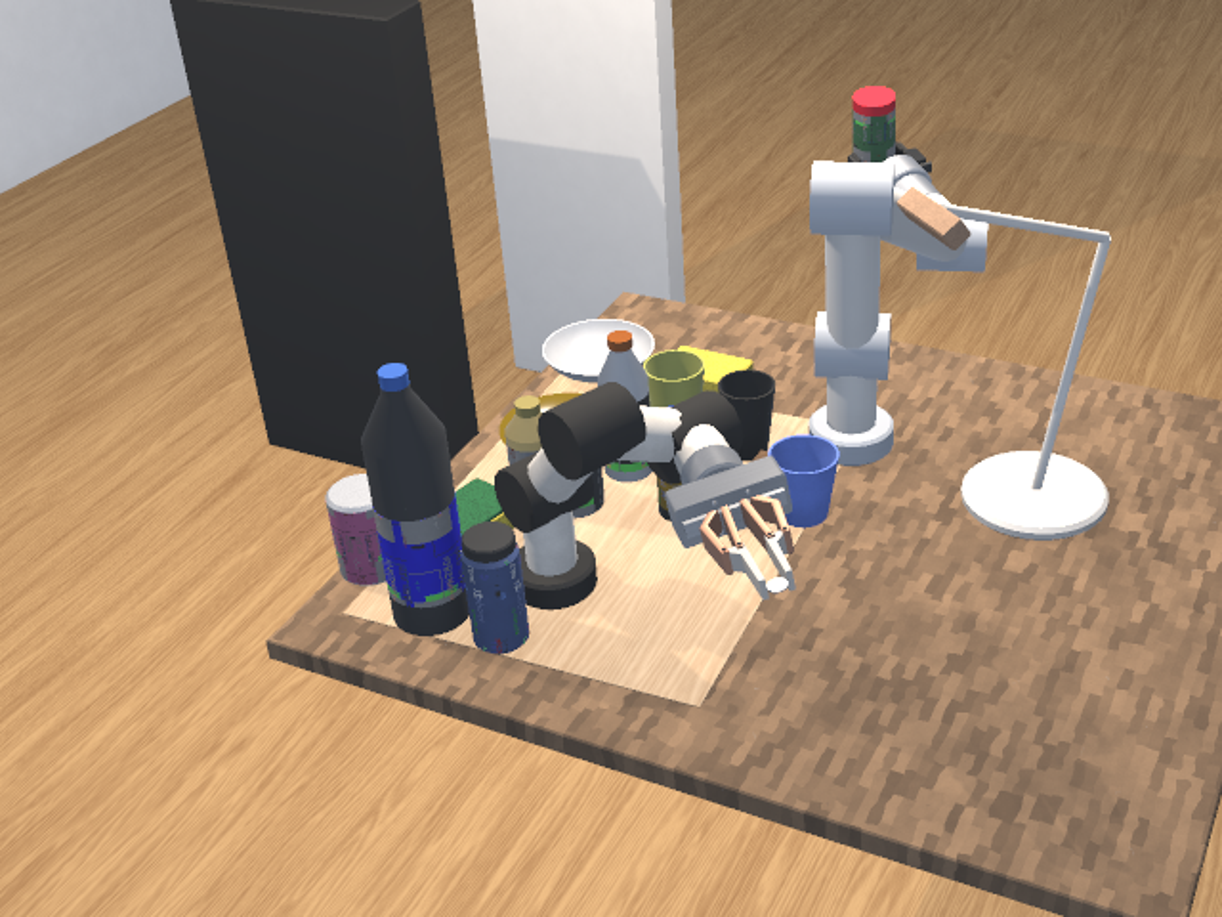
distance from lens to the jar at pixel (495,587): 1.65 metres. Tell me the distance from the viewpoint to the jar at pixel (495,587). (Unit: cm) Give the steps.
Distance from the camera = 165.0 cm (given)
So the depth is 165.0 cm.
